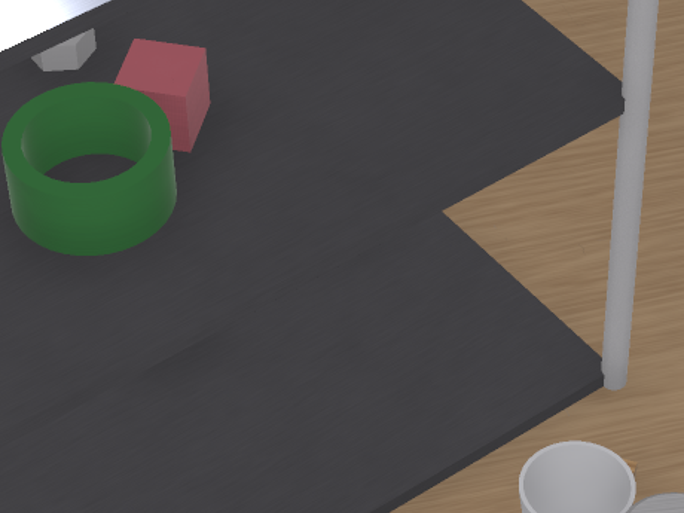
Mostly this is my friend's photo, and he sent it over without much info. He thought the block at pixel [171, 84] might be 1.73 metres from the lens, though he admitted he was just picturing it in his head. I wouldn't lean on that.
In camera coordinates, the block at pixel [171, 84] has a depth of 1.52 metres.
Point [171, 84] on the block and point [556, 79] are 0.24 metres apart.
